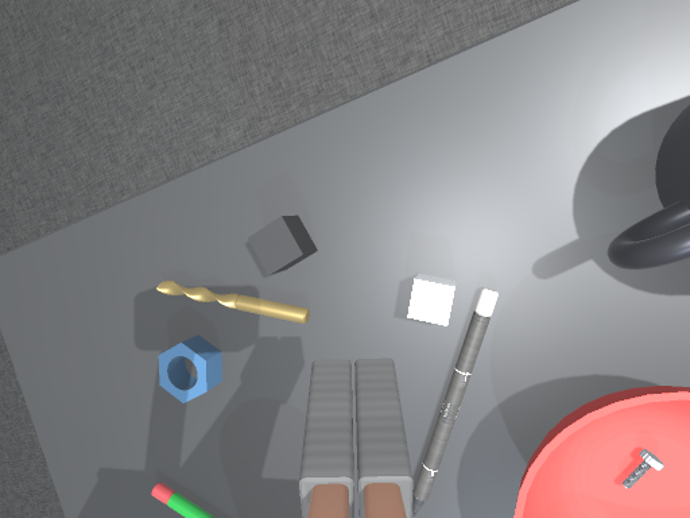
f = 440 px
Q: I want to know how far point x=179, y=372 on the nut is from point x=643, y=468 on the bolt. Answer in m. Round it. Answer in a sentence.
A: Measured in 3D, the distance from point x=179, y=372 on the nut to point x=643, y=468 on the bolt is 0.25 meters.
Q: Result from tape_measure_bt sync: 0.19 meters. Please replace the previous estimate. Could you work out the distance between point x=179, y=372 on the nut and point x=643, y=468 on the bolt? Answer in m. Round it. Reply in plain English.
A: Straight-line distance, point x=179, y=372 on the nut to point x=643, y=468 on the bolt: 0.19 meters.
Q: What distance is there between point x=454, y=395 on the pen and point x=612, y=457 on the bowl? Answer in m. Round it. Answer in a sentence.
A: Measured in 3D, the distance from point x=454, y=395 on the pen to point x=612, y=457 on the bowl is 0.06 meters.
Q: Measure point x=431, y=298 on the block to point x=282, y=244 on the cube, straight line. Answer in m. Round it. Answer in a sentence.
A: In the real scene, point x=431, y=298 on the block and point x=282, y=244 on the cube are separated by 0.06 meters, point to point.
